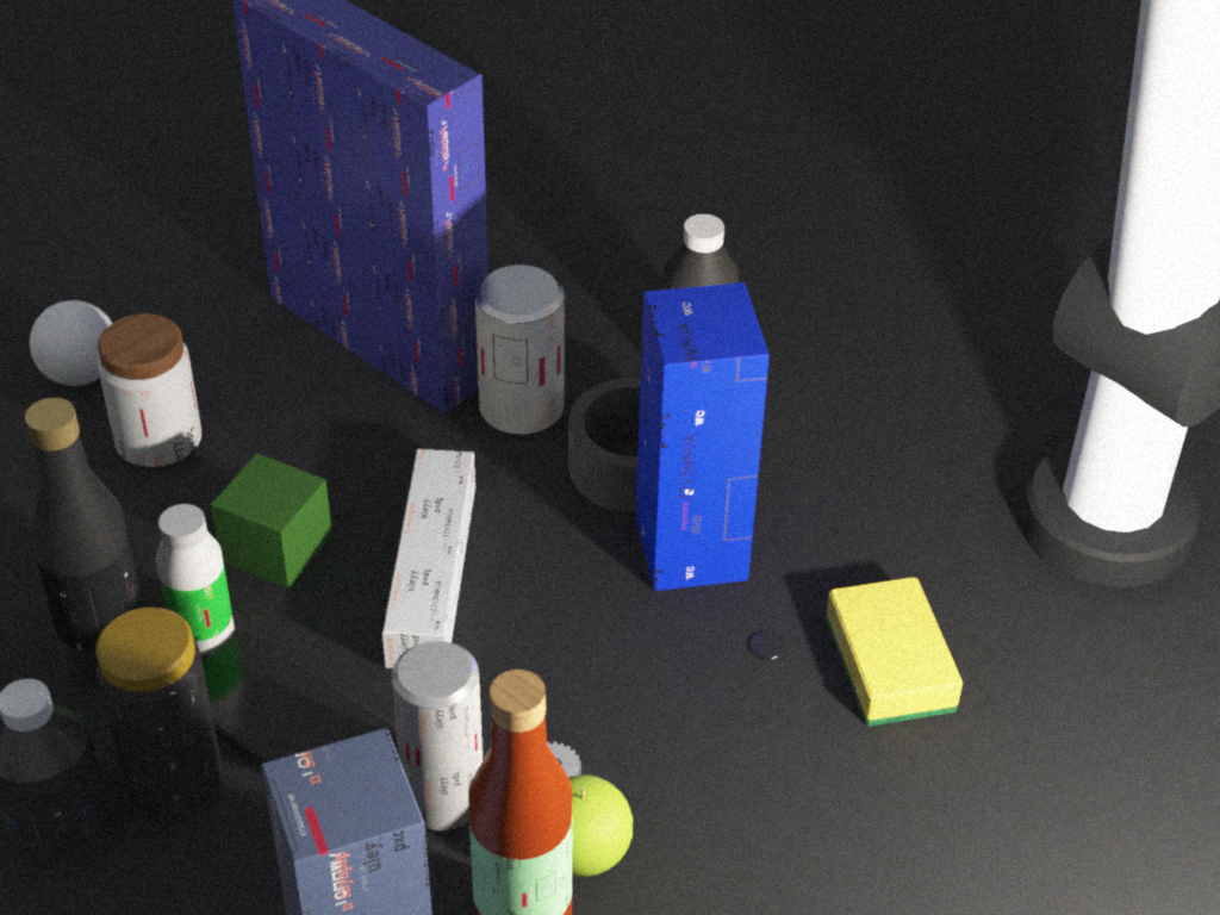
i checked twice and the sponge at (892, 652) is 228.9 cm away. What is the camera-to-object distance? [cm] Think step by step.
Depth = 228.9 cm (given)
Answer: 228.9 cm
